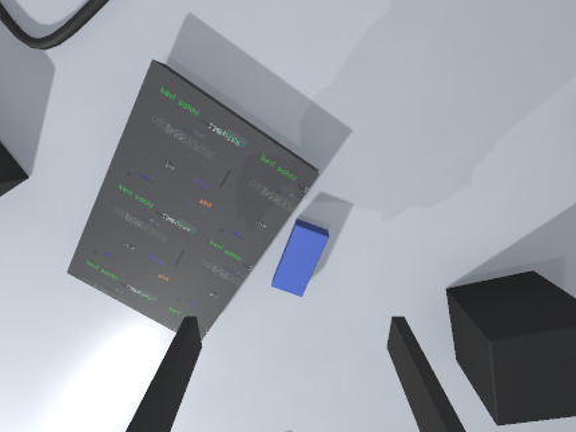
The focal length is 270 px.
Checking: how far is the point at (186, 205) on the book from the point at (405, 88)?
roughly 15.7 centimeters
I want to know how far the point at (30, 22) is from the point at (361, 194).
About 23.4 centimeters apart.
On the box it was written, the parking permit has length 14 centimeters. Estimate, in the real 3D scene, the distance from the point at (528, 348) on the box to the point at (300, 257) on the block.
It's about 14.3 centimeters.
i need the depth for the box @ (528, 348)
Estimated at 15.5 centimeters.
